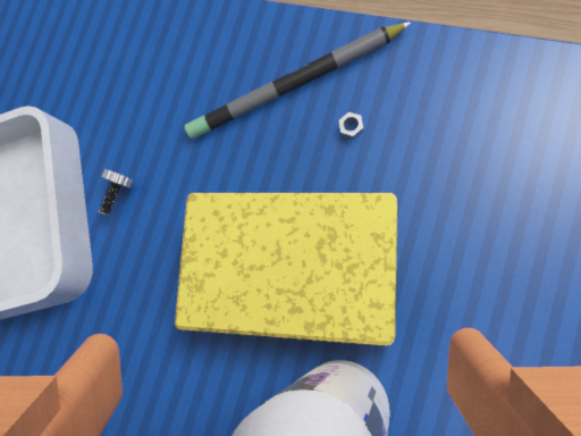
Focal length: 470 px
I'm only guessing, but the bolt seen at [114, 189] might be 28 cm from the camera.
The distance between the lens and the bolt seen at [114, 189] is 29 cm.
